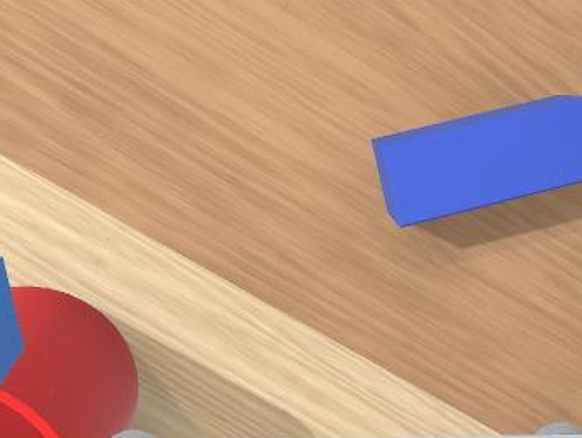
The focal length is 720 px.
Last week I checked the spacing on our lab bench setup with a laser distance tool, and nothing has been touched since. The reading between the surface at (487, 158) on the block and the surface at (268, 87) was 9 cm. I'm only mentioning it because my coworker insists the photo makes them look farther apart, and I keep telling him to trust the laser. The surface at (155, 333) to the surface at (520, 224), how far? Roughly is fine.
16 cm
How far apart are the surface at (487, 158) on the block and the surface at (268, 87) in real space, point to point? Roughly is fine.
9 cm
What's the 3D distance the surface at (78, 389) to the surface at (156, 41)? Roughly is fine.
13 cm
